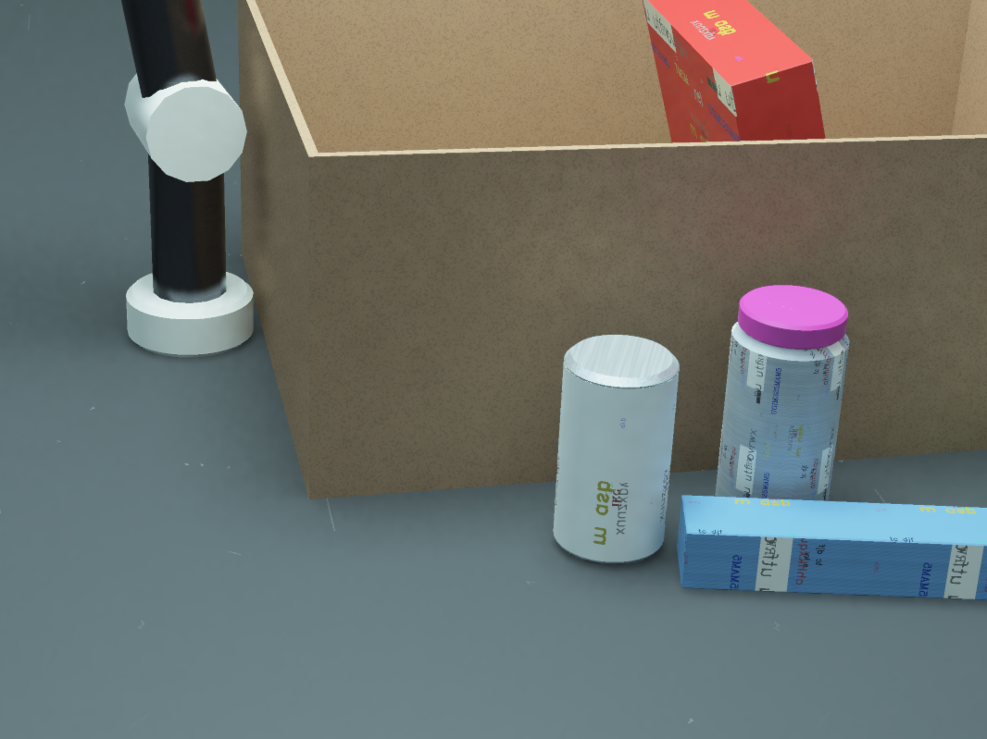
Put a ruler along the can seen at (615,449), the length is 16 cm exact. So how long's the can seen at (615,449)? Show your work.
Actual span = 16.0 cm (from the question)
There's nothing to calculate: the length is 16.0 cm.
